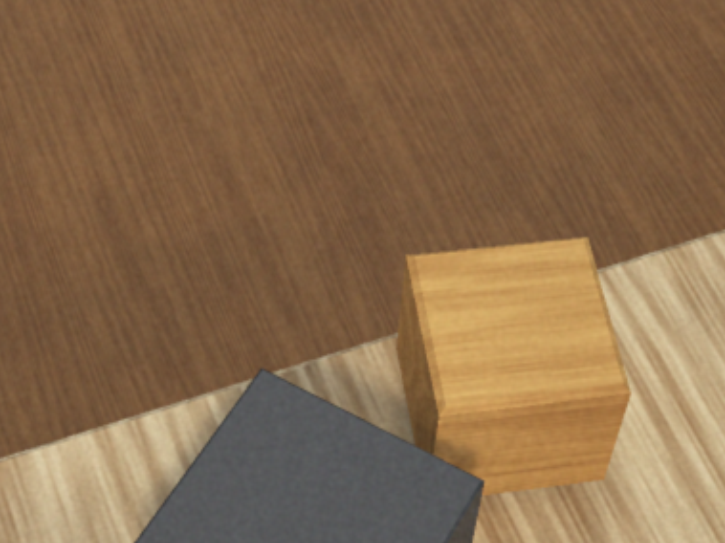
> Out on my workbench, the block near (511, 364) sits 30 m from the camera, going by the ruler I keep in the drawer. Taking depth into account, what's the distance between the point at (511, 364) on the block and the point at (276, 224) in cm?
114.2 centimeters
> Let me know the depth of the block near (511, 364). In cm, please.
That 30 m doesn't fit this picture. I'd estimate 29.7 centimeters.
